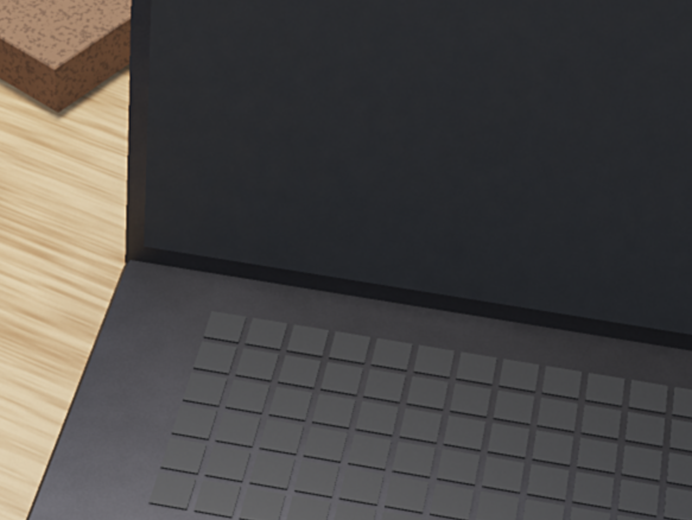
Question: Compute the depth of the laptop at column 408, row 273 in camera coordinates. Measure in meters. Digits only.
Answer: 0.844

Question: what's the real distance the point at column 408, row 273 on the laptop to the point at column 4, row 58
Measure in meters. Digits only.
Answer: 0.259

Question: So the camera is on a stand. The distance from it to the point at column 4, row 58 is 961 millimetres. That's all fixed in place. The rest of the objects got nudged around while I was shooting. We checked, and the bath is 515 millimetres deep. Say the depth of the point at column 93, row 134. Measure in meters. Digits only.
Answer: 0.947

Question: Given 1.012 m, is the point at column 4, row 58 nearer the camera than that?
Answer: Yes

